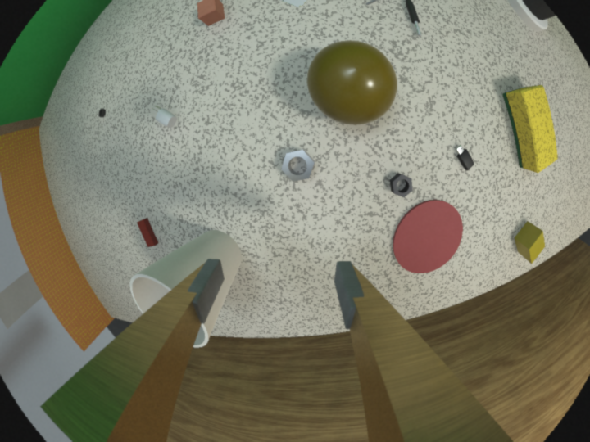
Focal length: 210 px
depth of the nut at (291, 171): 181 mm
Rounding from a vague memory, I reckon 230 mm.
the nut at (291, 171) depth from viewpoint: 181 mm
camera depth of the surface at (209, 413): 358 mm
